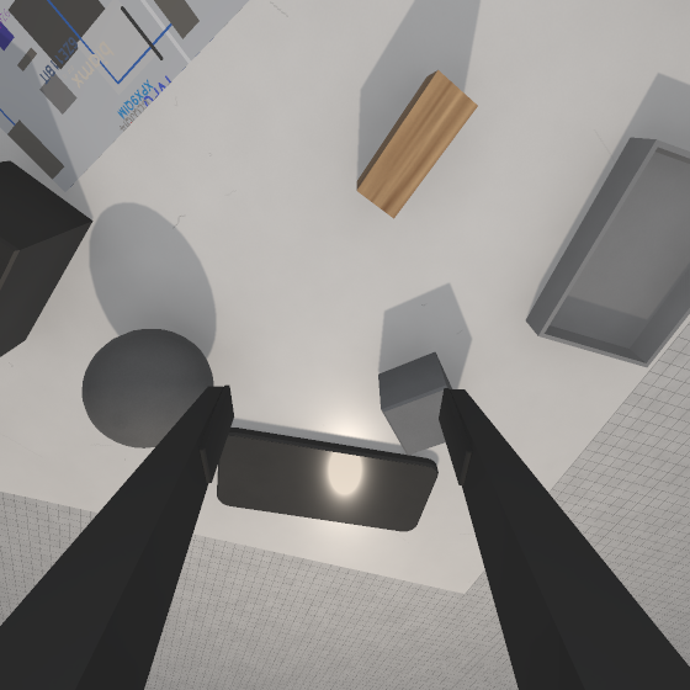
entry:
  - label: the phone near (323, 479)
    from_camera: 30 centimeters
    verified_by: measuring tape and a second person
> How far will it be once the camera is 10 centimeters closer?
20 centimeters
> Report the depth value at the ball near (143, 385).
approx. 20.1 centimeters
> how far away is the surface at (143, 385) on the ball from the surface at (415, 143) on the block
approx. 16.8 centimeters
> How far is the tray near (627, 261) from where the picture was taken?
approx. 22 centimeters
